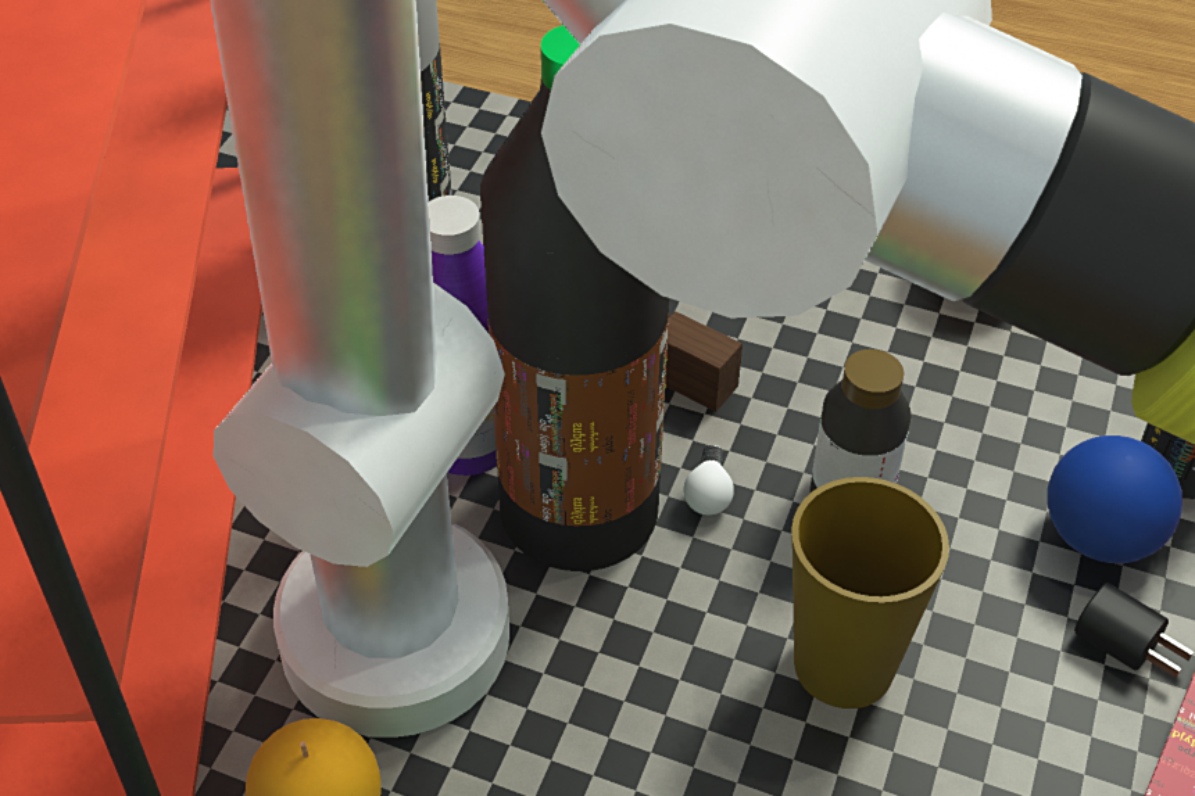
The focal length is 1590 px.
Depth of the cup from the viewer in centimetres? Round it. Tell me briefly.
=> Depth: 79 cm.
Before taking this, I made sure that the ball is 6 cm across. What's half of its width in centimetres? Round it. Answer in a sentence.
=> That would be 3 cm.
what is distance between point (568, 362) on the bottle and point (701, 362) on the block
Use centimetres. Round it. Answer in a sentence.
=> It comes to 18 cm.
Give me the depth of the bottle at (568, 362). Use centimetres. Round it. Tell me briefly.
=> Depth: 68 cm.
